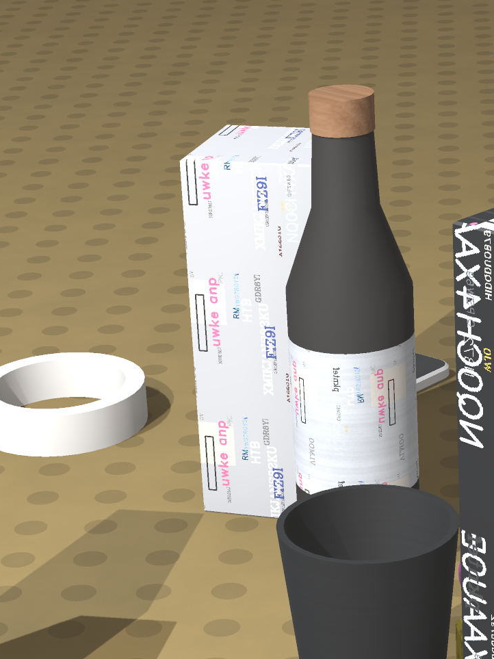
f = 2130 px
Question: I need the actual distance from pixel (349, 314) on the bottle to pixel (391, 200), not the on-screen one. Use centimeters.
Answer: 62.9

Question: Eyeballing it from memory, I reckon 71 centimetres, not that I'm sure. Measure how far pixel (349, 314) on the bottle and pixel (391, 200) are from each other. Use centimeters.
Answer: 62.9

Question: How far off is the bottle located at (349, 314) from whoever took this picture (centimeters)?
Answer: 97.5

